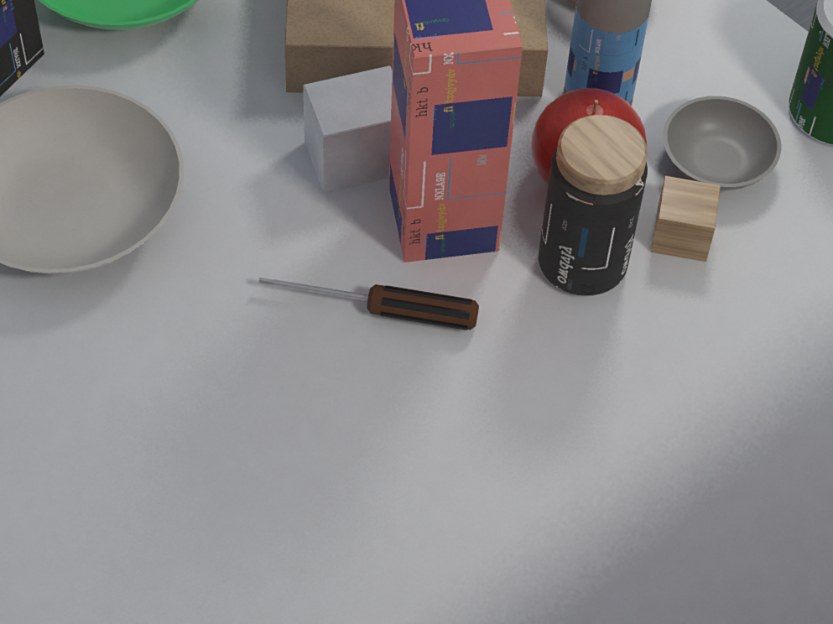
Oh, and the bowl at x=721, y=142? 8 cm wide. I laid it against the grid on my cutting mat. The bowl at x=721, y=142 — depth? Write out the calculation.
True size = 8.0 cm (from the question)
Opposite edges: (665, 123), (777, 160)
Apparent size = √((777 - 665)² + (160 - 123)²) = 118 px
Focal length ≈ 1860 px
Depth = focal length × true size / apparent size = 1860 × 8.0 / 118 = 126.1 cm
